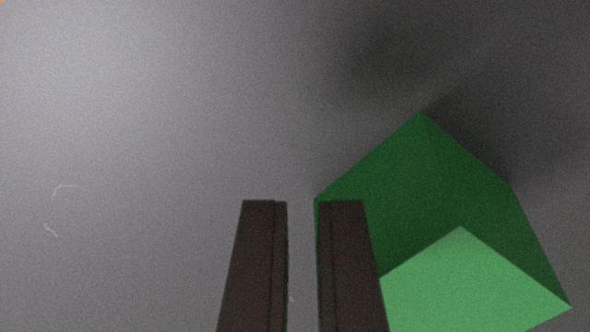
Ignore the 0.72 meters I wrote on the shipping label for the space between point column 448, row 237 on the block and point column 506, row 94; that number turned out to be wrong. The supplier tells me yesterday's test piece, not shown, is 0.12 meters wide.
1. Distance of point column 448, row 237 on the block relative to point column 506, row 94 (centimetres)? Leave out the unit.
4.2
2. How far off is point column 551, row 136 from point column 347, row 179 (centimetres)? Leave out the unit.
4.9
